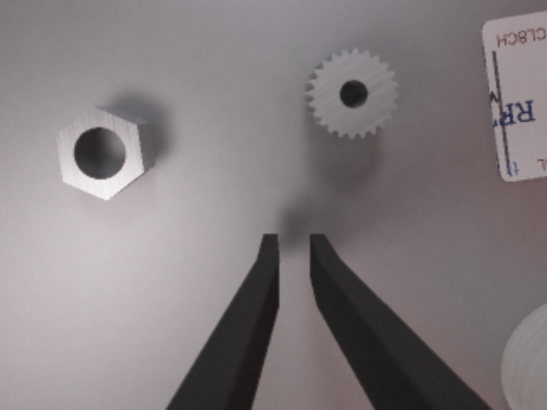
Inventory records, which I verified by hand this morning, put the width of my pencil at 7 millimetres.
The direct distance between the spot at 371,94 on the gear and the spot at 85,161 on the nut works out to 93 millimetres.
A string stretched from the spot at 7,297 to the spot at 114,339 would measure 41 millimetres.
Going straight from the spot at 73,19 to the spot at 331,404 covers 161 millimetres.
